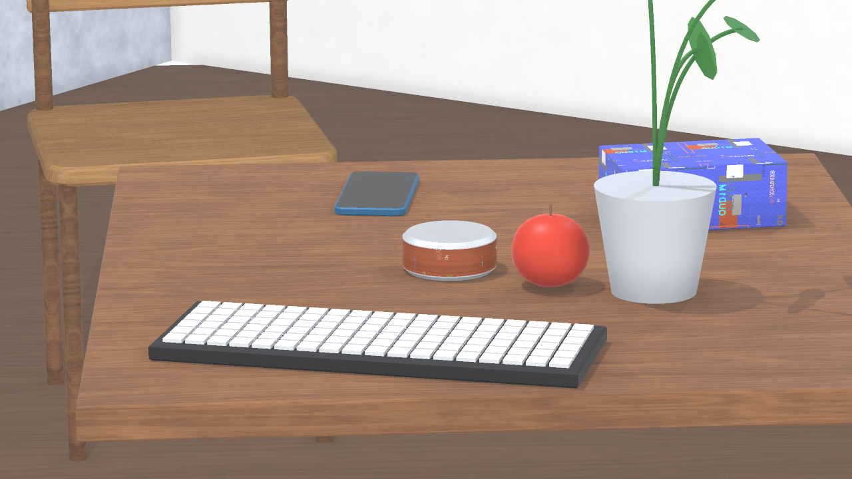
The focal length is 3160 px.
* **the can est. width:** 0.08 m
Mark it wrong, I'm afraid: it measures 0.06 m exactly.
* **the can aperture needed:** 0.06 m
